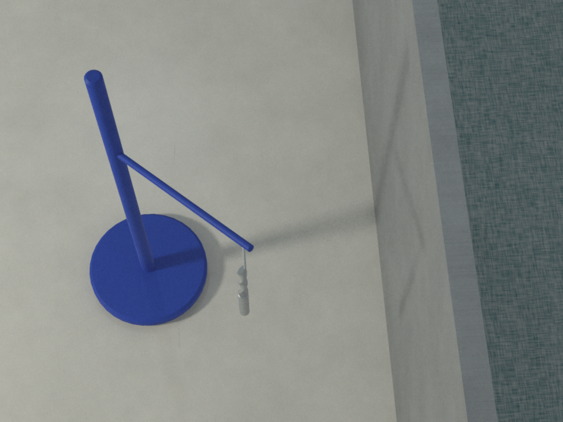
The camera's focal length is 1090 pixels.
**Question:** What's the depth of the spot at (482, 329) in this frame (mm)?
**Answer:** 754 mm

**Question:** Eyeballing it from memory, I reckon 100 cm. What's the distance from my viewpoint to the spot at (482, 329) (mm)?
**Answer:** 754 mm

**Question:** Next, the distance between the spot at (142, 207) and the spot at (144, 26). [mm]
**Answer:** 236 mm

